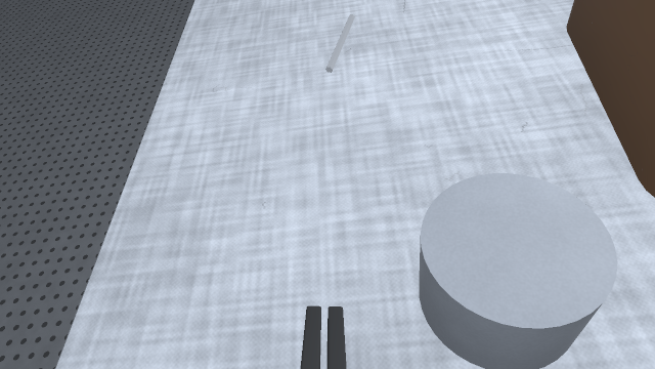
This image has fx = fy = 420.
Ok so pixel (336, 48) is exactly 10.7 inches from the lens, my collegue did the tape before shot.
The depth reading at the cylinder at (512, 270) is 4.8 inches.
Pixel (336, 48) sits 10.7 inches from the camera.
